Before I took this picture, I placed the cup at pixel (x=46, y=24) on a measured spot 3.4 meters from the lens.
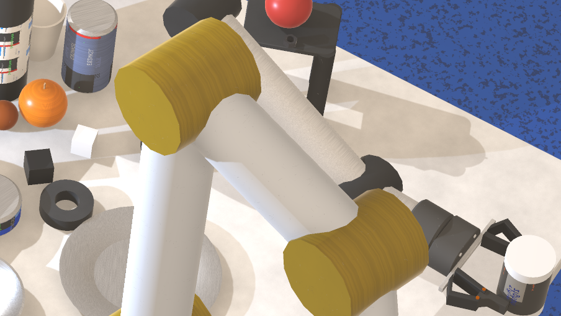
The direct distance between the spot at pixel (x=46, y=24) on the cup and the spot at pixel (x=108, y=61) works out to 0.1 meters.
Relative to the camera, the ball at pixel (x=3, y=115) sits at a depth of 3.3 meters.
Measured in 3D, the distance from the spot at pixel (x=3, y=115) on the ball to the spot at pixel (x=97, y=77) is 0.1 meters.
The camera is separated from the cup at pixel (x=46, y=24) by 3.4 meters.
